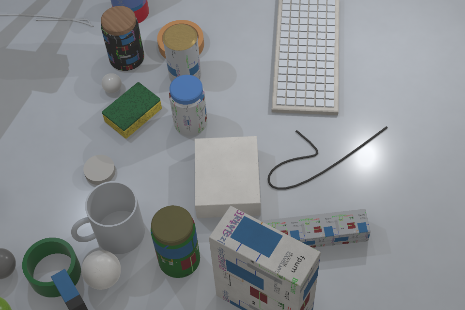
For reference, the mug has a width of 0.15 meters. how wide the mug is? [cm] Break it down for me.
True size ≈ 15.0 cm (as stated)
Answer: 15.0 cm
